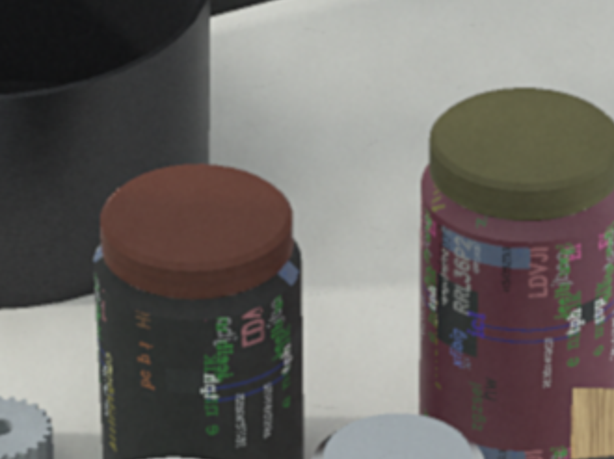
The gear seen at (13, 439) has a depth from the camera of 143 cm.
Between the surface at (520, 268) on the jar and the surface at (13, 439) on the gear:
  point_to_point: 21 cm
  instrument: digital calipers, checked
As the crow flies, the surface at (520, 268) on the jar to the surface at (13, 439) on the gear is 21 cm.
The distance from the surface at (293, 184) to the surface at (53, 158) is 14 cm.
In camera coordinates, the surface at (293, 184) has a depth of 161 cm.
